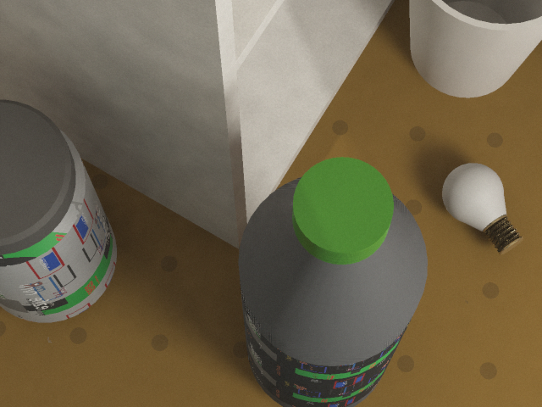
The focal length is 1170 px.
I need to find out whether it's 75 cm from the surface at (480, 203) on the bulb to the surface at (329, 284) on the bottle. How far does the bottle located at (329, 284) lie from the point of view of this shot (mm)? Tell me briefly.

Approximately 372 millimetres.

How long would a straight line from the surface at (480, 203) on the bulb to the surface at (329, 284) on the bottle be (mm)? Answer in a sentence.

It comes to 188 millimetres.

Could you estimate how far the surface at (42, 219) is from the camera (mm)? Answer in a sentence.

The camera is 436 millimetres from the surface at (42, 219).

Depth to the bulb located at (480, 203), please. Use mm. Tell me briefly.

541 millimetres from the camera.

